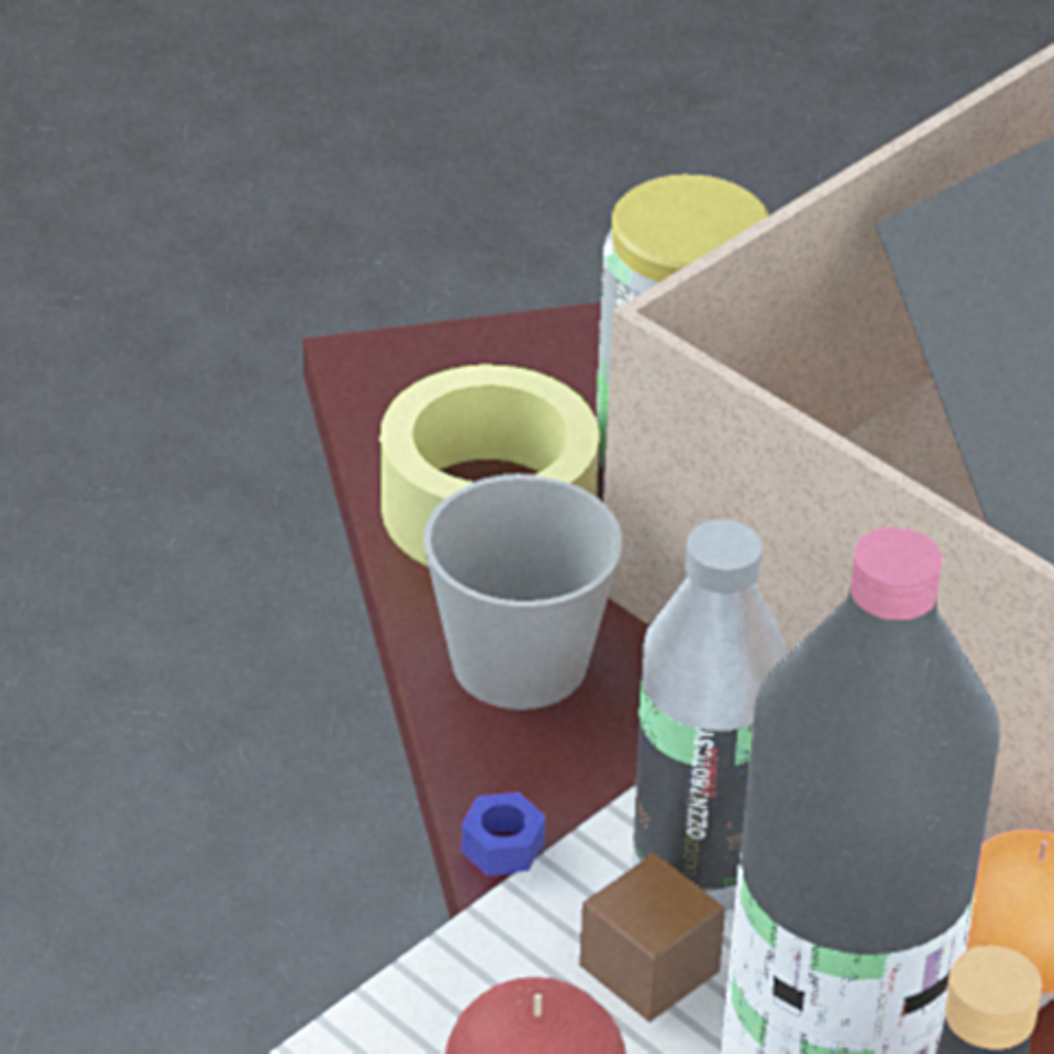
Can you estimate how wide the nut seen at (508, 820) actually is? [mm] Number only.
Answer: 36
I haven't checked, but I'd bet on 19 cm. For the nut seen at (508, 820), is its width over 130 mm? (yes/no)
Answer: No
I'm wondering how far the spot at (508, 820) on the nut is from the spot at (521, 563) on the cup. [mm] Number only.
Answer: 145
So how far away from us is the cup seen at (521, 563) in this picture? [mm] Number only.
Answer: 1517
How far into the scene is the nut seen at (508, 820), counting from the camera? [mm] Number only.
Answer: 1427
